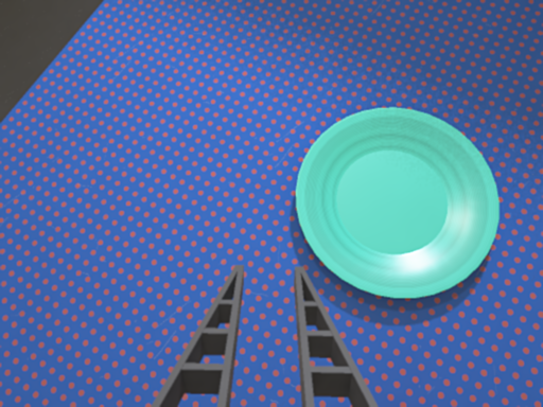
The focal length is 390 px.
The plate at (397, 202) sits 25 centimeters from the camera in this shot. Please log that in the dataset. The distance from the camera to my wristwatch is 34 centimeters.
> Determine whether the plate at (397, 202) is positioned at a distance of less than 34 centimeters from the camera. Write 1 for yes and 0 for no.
1
